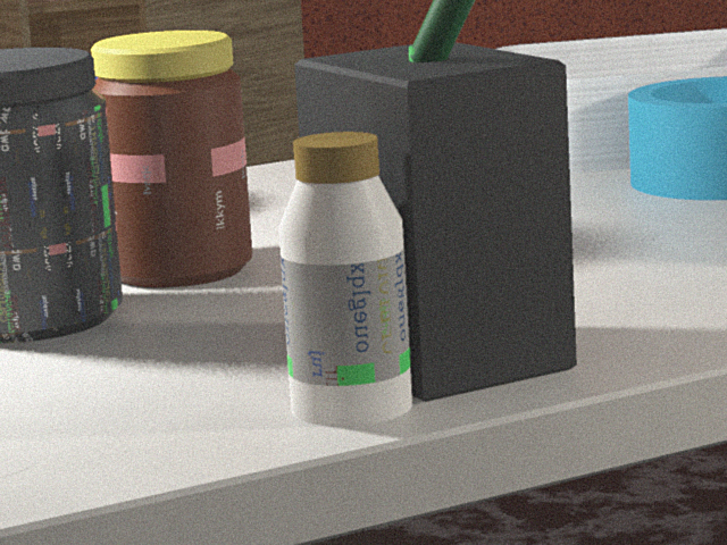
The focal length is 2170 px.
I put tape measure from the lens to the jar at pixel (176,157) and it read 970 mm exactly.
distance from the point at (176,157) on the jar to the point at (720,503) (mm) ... 1798
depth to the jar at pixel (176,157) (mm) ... 970
